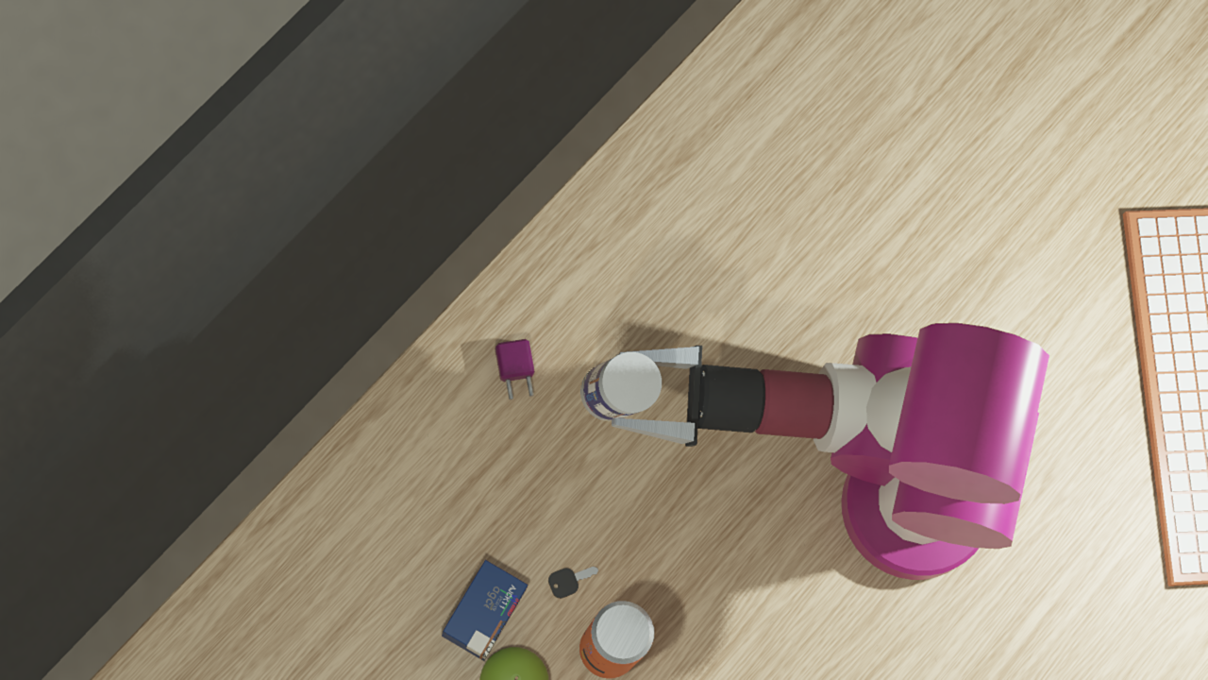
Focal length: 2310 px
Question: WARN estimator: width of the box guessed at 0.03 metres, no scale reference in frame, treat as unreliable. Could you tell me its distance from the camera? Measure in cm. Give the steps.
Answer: Real span ≈ 4.5 cm
Opposite edges: (462, 597), (506, 623)
Apparent span = √((506 - 462)² + (623 - 597)²) = 51 px
Distance = focal length × real span / apparent span = 2310 × 4.5 / 51 = 203.8 cm
